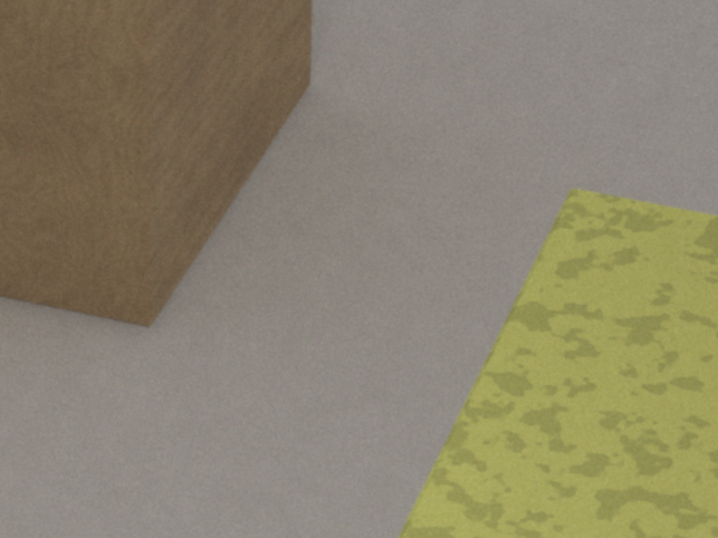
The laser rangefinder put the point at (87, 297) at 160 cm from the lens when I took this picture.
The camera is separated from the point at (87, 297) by 160 cm.
